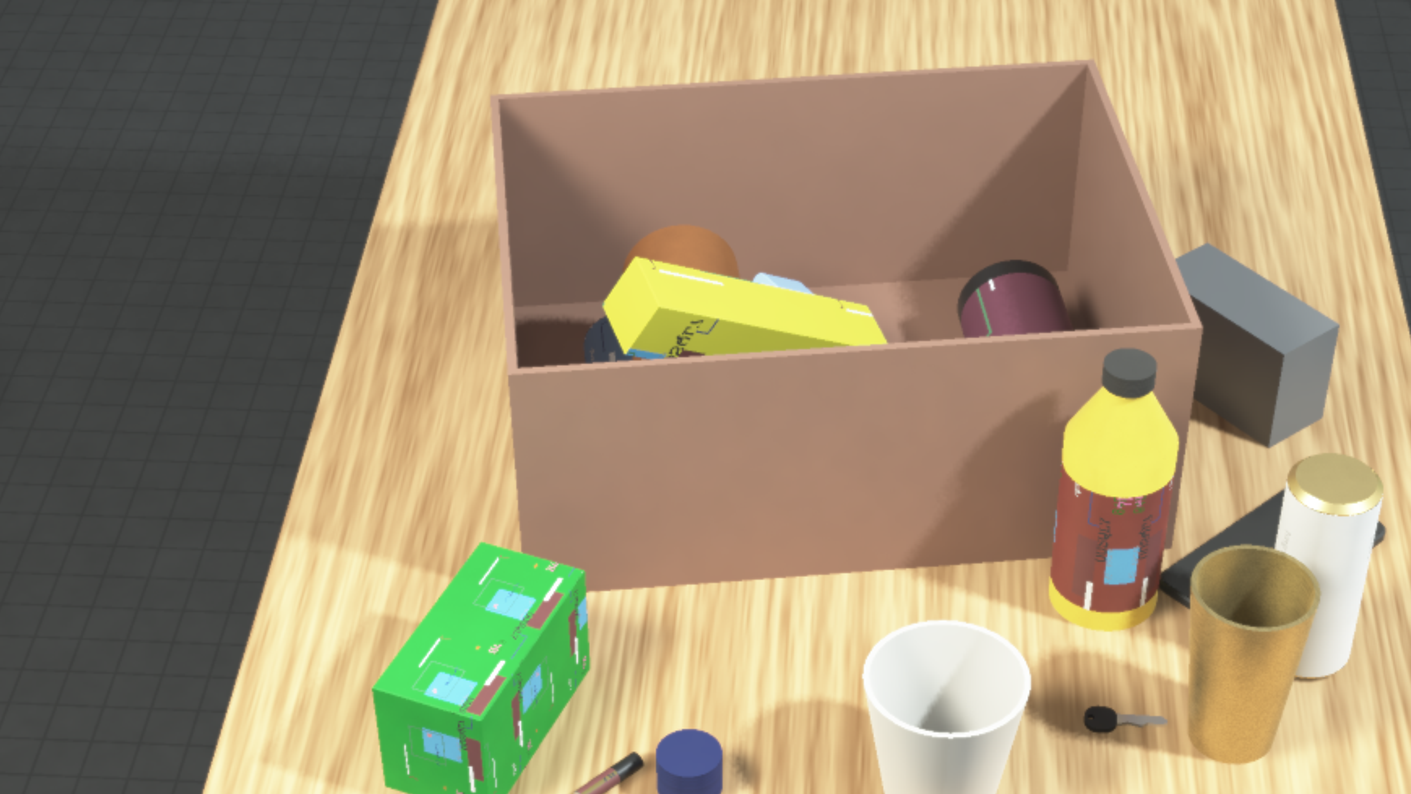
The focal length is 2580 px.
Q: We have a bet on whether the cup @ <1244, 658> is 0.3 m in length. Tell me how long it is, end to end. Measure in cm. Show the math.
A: Distance ≈ 144.2 cm
Edges: (1250, 762), (1256, 546)
Apparent span = √((1256 − 1250)² + (762 − 546)²) = 216 px
Actual span = distance × apparent span / focal length = 144.2 × 216 / 2580 = 12.1 cm
